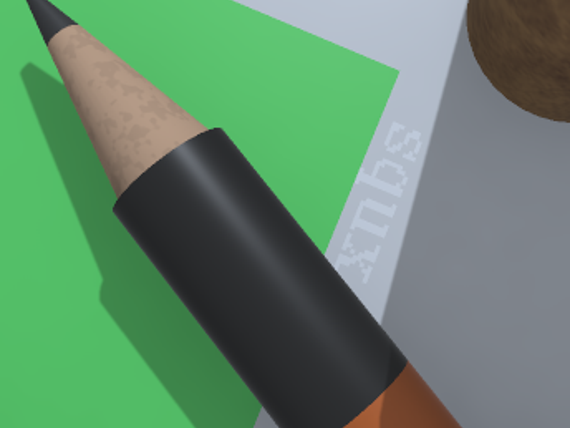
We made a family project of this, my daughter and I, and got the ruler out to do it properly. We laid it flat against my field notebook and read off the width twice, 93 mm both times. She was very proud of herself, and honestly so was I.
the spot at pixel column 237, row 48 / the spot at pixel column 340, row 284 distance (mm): 41
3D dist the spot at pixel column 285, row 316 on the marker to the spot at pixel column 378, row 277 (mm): 24
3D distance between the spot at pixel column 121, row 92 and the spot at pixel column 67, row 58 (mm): 9
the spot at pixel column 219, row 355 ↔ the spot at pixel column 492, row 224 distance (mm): 44
